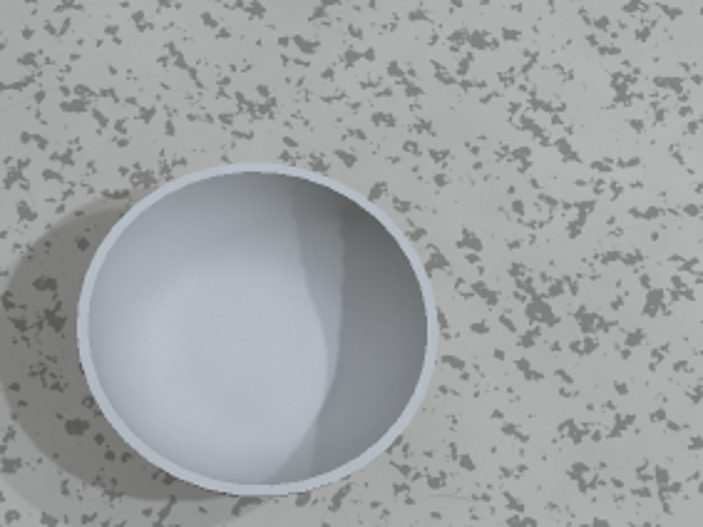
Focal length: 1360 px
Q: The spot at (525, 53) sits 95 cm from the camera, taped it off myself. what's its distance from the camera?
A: 95 cm
